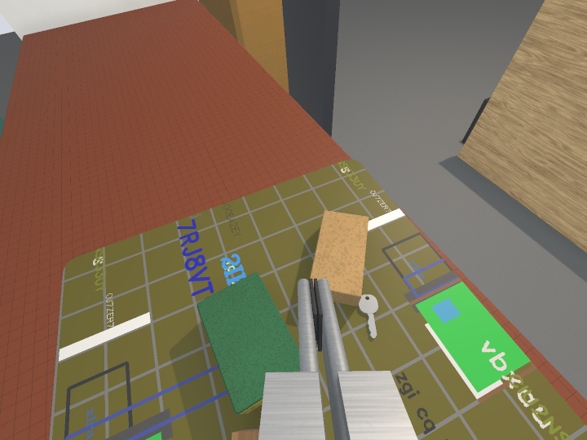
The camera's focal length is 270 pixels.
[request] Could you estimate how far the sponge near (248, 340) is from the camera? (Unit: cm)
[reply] 23.2 centimeters
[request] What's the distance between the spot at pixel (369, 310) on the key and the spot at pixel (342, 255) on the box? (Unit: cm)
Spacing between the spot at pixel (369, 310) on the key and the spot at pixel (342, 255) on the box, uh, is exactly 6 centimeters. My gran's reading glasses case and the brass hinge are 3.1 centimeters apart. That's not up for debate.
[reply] 6 centimeters
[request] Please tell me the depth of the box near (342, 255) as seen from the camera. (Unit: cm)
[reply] 27.9 centimeters
